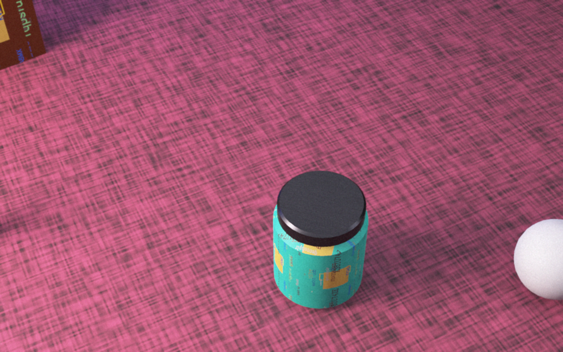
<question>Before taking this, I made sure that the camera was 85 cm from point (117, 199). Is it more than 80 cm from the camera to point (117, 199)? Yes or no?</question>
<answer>yes</answer>
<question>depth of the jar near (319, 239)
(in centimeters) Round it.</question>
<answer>approximately 68 cm</answer>
